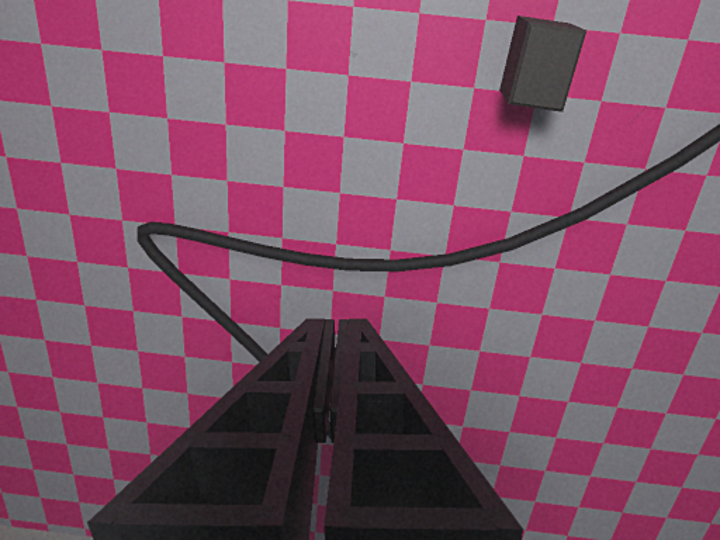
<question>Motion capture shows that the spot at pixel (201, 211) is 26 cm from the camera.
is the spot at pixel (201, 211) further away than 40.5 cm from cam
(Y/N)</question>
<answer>N</answer>
